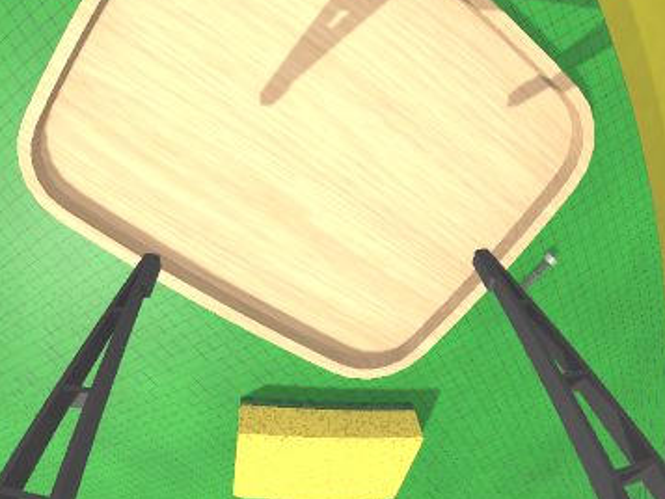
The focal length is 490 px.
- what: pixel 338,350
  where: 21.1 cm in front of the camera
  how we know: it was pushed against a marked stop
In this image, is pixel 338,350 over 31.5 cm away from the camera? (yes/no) No
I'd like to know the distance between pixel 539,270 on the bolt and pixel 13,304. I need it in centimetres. 23.5
